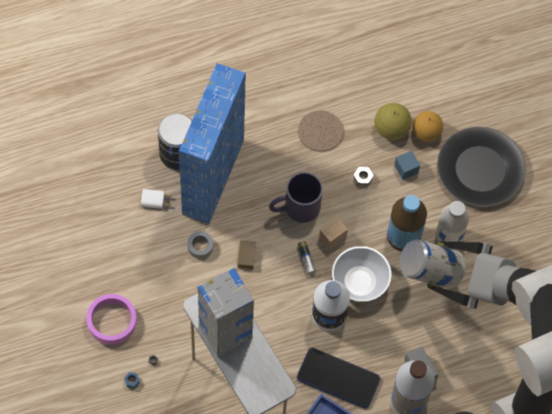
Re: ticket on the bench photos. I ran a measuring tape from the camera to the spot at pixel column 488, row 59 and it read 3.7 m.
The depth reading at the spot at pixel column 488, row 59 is 3.7 m.
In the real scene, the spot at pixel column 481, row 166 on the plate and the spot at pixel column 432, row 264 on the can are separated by 0.3 m, point to point.
